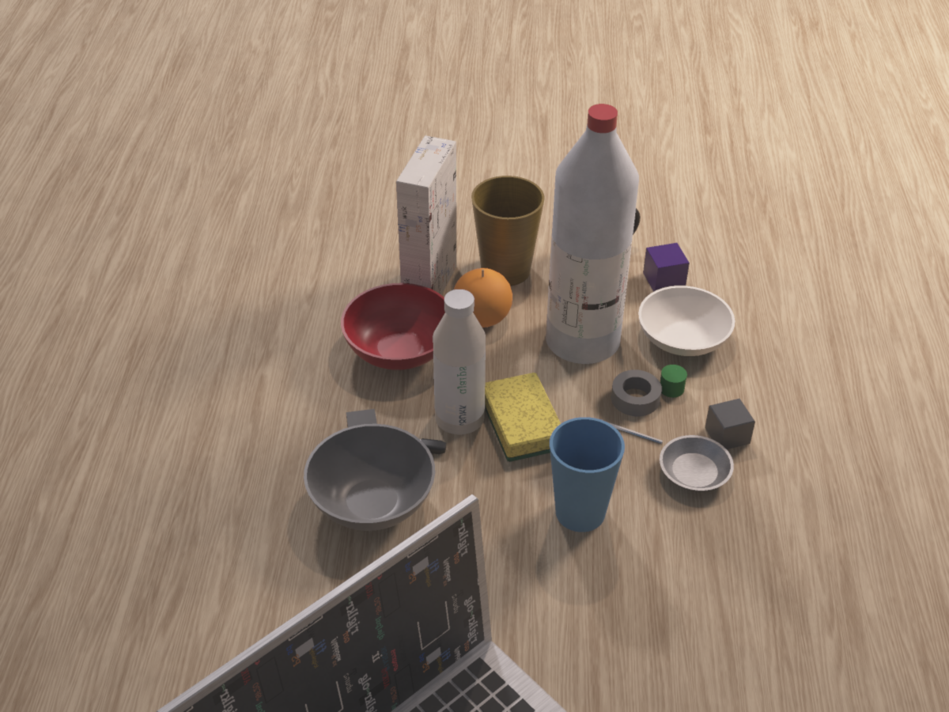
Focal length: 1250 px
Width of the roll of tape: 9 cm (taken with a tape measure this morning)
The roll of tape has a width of 9 cm.
